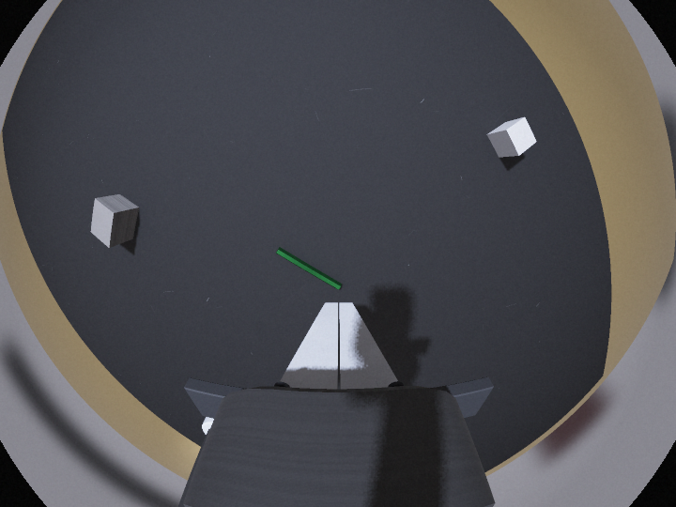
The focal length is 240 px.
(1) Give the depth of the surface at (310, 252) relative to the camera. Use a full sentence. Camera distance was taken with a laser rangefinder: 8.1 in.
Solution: Along the camera's viewing axis, the surface at (310, 252) is 8.1 in out.
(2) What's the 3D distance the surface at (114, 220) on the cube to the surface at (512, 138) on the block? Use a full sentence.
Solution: The straight-line distance between the surface at (114, 220) on the cube and the surface at (512, 138) on the block is 14.4 in.
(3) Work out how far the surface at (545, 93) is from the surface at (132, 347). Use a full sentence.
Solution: The vector from the surface at (545, 93) to the surface at (132, 347) has a length of 25 in.
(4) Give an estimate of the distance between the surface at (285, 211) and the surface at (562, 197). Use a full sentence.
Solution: From the surface at (285, 211) to the surface at (562, 197) it is 12.2 in.
